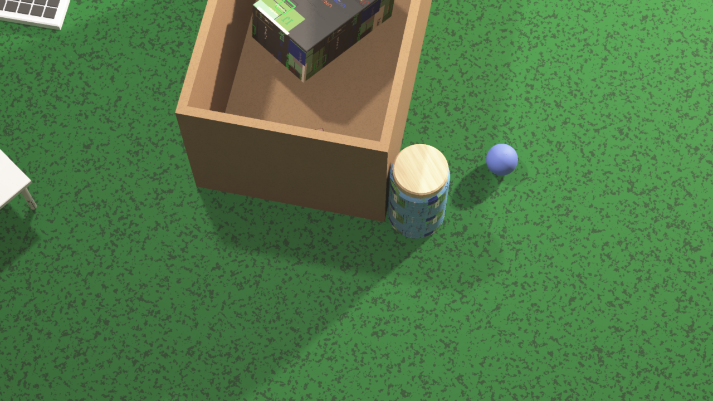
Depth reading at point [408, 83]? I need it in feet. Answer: 5.6 feet
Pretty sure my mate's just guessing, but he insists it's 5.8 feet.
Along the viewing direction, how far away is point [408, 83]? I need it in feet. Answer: 5.6 feet
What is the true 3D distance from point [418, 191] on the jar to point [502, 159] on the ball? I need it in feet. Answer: 0.6 feet
